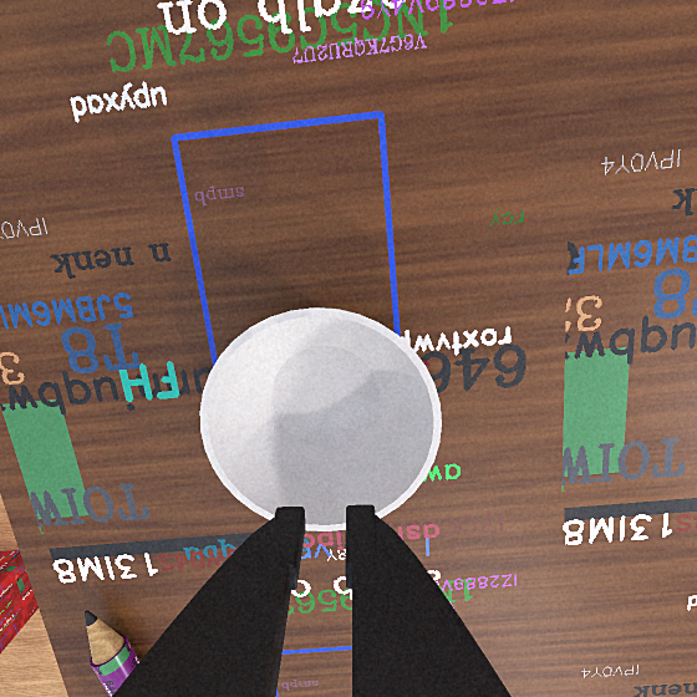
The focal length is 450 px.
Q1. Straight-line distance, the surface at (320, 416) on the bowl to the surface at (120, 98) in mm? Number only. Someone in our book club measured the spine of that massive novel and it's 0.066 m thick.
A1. 153

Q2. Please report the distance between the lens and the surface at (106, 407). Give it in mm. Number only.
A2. 210

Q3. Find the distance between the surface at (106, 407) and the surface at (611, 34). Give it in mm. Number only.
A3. 261

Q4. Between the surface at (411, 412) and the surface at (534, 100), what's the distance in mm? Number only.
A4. 133

